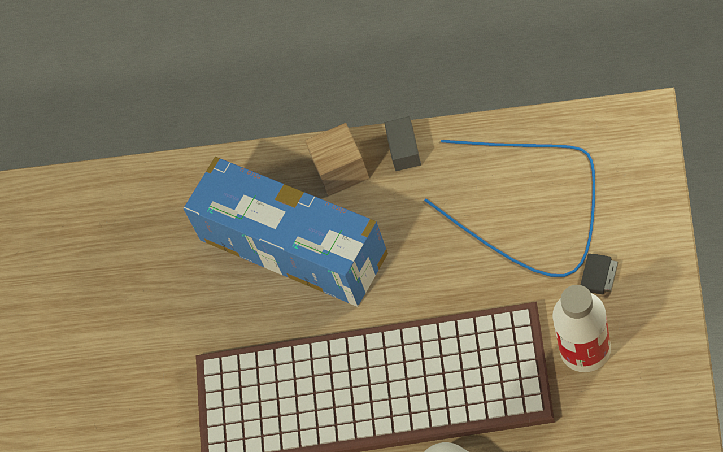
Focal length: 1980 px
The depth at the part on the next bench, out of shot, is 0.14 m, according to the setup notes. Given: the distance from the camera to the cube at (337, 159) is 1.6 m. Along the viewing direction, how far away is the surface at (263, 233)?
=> 1.56 m.
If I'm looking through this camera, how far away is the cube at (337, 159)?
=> 1.6 m.
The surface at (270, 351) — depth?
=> 1.56 m.
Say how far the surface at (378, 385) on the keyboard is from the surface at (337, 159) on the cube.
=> 0.19 m.
